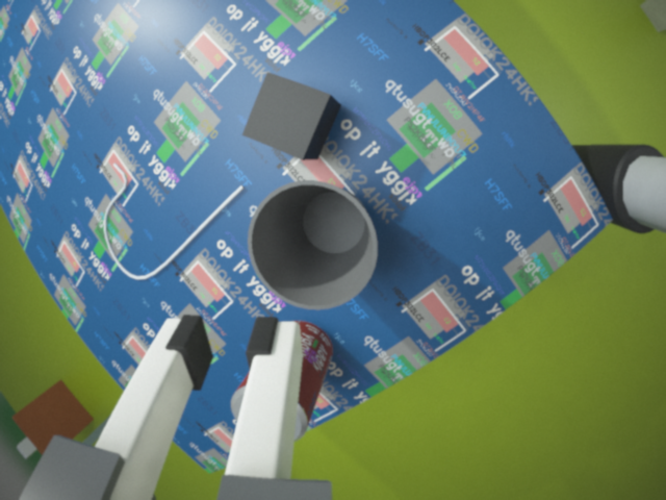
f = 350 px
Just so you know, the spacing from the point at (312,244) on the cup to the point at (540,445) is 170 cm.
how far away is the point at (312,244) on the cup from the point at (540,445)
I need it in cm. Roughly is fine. 170 cm
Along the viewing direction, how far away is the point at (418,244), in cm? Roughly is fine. roughly 30 cm
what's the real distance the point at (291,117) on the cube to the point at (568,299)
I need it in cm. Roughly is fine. roughly 129 cm
